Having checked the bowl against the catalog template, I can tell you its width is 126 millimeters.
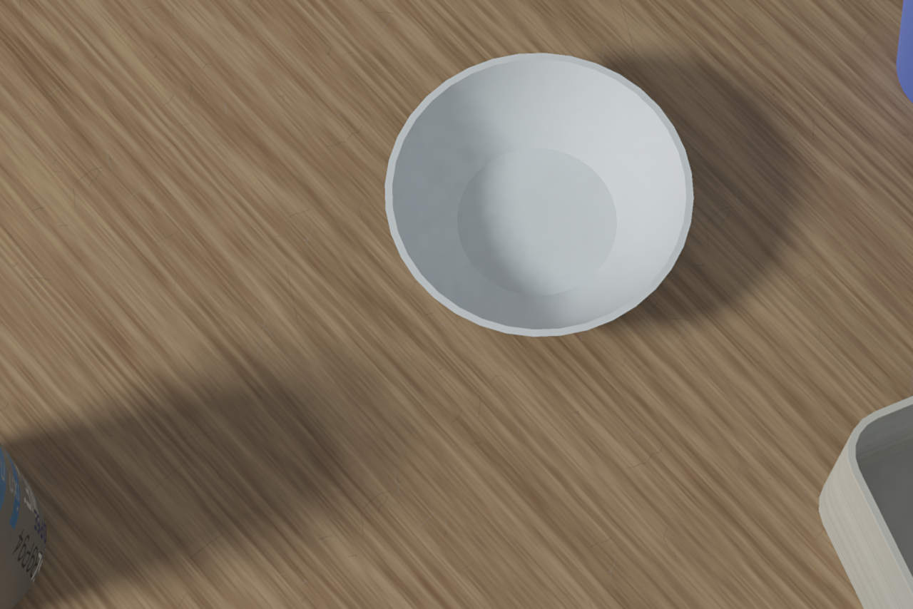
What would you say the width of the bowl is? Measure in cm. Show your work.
Physical span = 12.6 cm, as given
No estimate is needed, so the answer is 12.6 cm.
